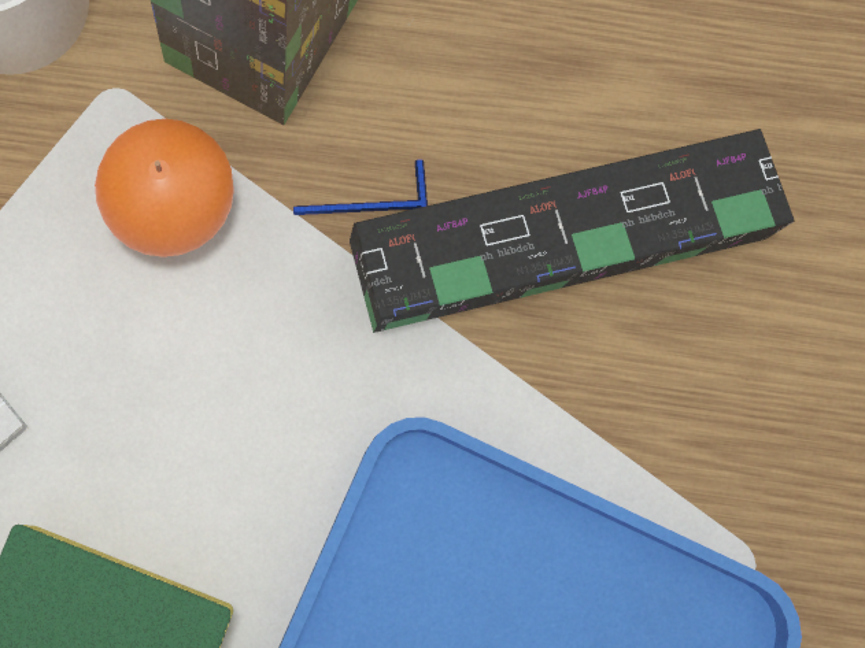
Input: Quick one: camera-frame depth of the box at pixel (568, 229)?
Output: 586 mm
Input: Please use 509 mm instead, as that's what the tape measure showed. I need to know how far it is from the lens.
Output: 509 mm
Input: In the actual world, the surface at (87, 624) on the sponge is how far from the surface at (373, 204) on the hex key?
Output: 204 mm
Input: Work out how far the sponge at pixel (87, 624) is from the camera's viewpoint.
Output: 465 mm
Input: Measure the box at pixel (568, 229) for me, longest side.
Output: 177 mm
